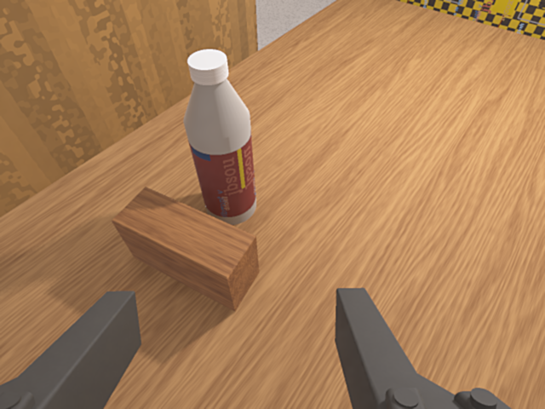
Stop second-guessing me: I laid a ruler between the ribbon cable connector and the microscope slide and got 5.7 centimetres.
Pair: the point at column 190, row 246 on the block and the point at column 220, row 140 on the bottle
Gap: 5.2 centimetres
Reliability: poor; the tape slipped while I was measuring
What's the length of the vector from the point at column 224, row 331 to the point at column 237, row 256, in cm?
My estimate is 8 centimetres.

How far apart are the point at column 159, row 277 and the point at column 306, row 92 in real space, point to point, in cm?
roughly 35.7 centimetres

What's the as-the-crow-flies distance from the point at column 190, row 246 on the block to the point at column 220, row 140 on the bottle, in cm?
I'd say 9.3 centimetres.

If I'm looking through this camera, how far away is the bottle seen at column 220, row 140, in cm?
About 29.9 centimetres.

